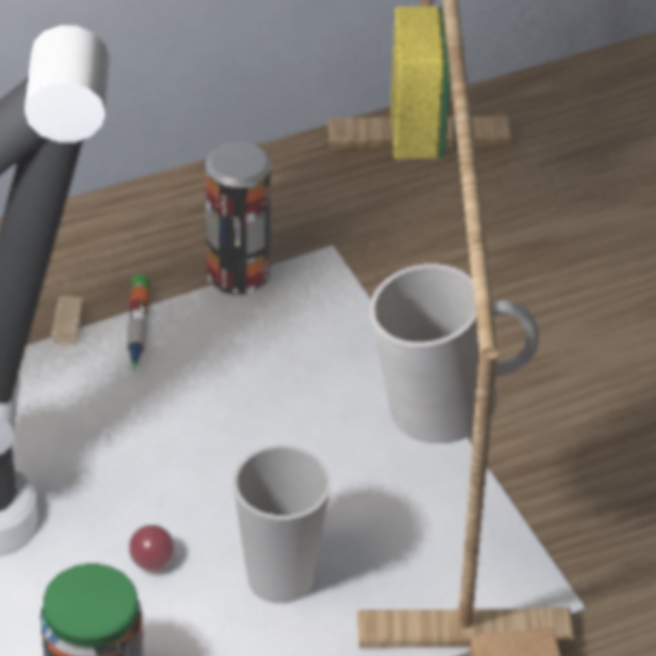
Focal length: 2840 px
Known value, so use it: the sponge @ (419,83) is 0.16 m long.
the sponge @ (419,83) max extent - 0.16 m
